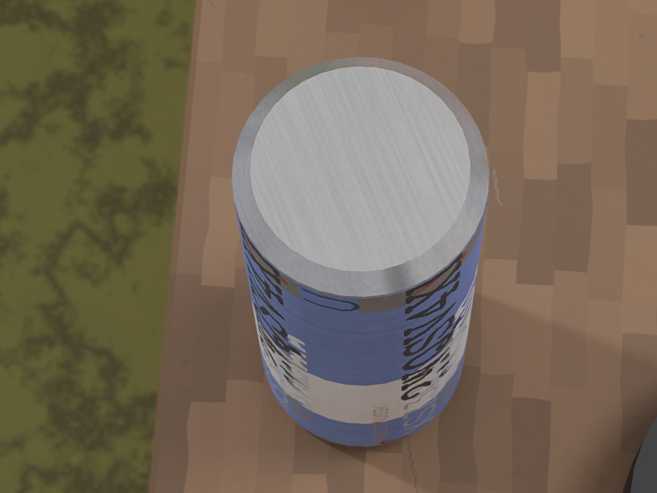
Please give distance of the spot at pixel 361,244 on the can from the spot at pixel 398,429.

About 4.7 in, straight-line.

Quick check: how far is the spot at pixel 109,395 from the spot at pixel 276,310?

They're about 33.6 in apart.

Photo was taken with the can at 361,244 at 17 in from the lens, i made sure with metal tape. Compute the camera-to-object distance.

Using the given value, 17 in.

